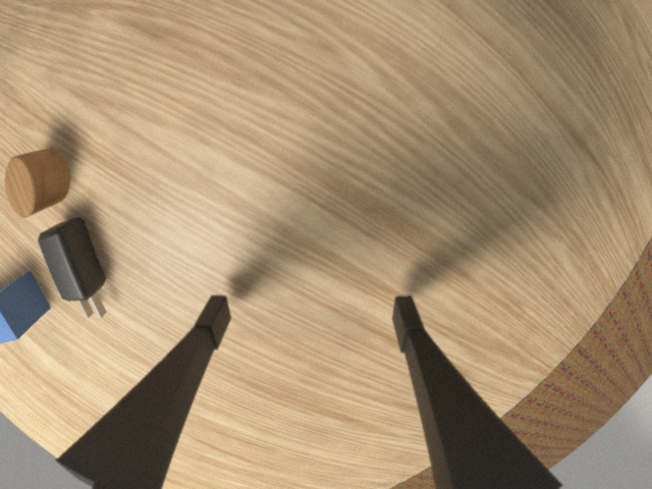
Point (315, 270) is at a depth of 13.6 centimeters.
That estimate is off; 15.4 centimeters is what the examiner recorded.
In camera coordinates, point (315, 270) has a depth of 15.4 centimeters.
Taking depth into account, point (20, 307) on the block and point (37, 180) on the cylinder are 12.1 centimeters apart.
